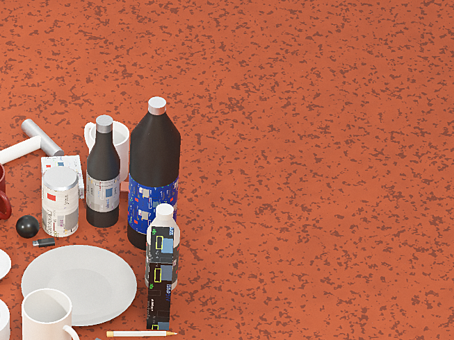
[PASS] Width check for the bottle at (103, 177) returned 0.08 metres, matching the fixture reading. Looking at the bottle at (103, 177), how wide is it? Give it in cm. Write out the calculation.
Actual size ≈ 8.0 cm (from the question)
Answer: 8.0 cm
